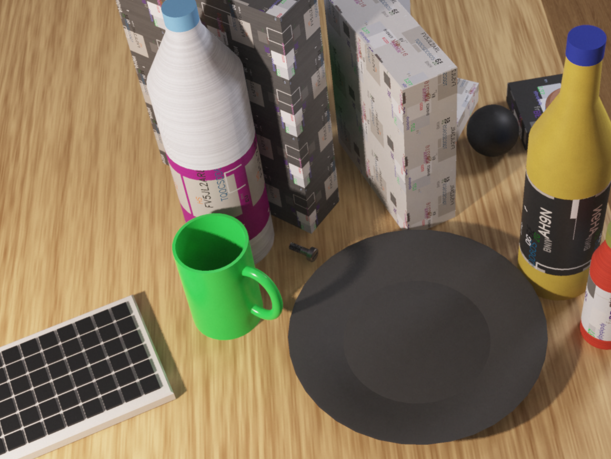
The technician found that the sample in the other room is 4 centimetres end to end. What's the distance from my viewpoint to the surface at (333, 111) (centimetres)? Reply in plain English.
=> Depth: 124.8 cm.
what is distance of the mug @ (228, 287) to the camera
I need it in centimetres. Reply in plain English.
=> The depth is 99.6 cm.
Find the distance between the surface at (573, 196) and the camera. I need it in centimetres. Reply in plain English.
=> I'd say 93.1 cm.
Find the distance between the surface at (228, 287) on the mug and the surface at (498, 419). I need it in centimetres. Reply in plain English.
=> Roughly 27.2 cm in a straight line.
